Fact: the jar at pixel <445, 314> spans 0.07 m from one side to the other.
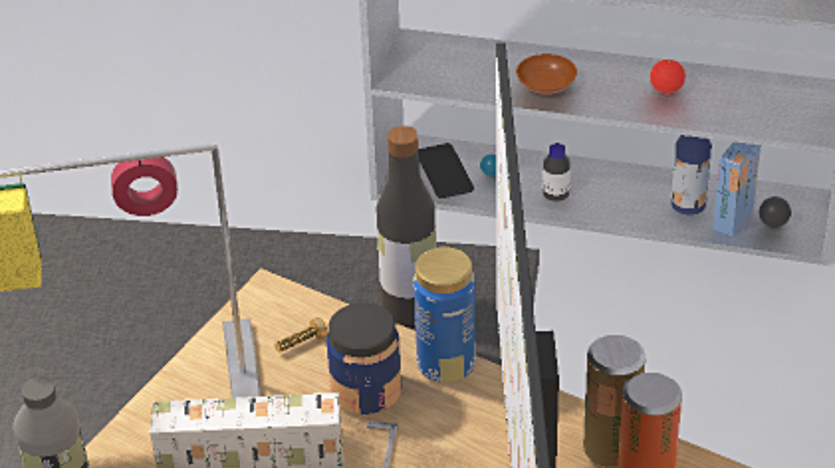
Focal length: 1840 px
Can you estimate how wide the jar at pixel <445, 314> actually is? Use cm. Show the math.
Physical span = 7.0 cm (your figure)
So the width is 7.0 cm.
